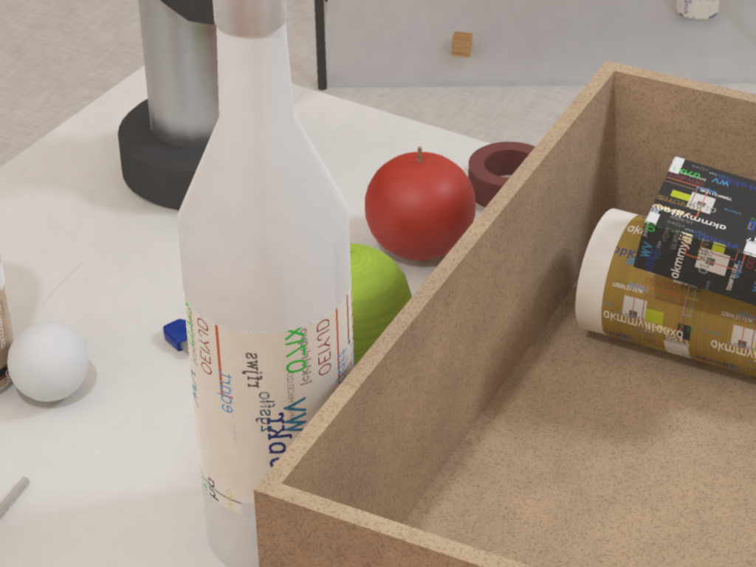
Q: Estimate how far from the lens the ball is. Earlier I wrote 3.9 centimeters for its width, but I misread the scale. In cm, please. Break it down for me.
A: Physical span ~ 4.2 cm
Opposite edges: (7, 361), (88, 361)
Span in pixels = 88 - 7 = 81 px
Focal length ~ 1970 px
Depth = focal length * physical span / span in pixels = 1970 * 4.2 / 81 = 102.1 cm
